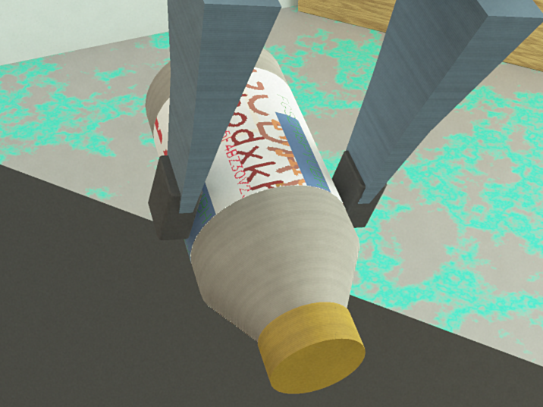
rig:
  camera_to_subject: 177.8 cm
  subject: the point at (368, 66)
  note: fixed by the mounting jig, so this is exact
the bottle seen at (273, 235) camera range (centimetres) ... 22.8
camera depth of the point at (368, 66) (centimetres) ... 177.8
